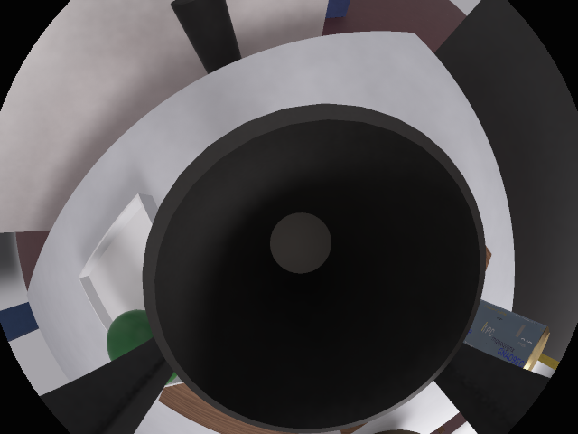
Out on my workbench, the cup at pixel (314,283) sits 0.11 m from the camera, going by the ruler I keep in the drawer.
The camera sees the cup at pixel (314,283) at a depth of 0.11 m.
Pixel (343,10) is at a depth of 0.671 m.
